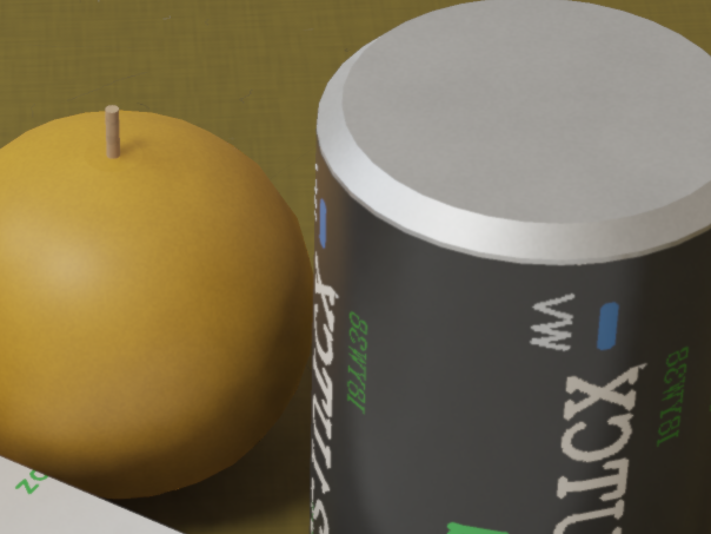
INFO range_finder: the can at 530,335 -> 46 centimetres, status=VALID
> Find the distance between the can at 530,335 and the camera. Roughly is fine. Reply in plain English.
The can at 530,335 has a depth from the camera of 46 centimetres.
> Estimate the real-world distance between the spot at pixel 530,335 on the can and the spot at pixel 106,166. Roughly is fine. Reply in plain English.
Measured point to point, the spot at pixel 530,335 on the can and the spot at pixel 106,166 are 11 centimetres apart.
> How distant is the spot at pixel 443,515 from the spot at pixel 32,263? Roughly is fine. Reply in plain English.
As the crow flies, the spot at pixel 32,263 to the spot at pixel 443,515 is 9 centimetres.
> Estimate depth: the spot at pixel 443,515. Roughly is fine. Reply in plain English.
The depth of the spot at pixel 443,515 is 49 centimetres.
